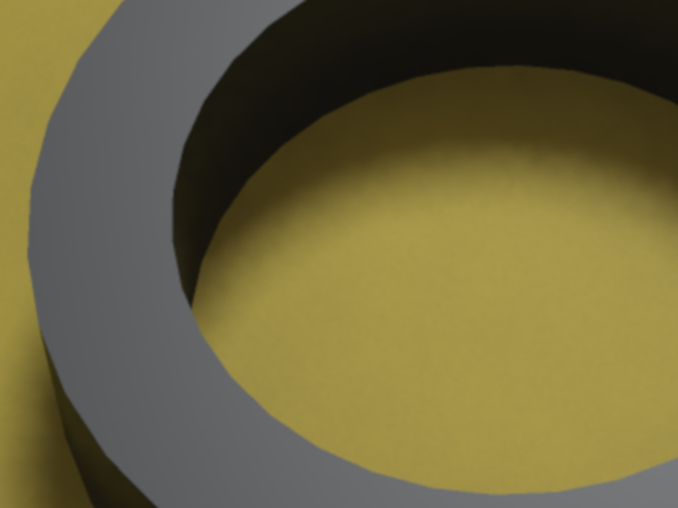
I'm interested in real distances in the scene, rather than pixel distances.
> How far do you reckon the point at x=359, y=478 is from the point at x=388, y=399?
In the real scene, the point at x=359, y=478 and the point at x=388, y=399 are separated by 3.4 cm, point to point.
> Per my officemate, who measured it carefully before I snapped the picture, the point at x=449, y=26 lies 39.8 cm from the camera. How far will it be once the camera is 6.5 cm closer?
It works out to 33.3 cm.
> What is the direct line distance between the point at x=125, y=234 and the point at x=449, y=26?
Measured in 3D, the distance from the point at x=125, y=234 to the point at x=449, y=26 is 5.9 cm.
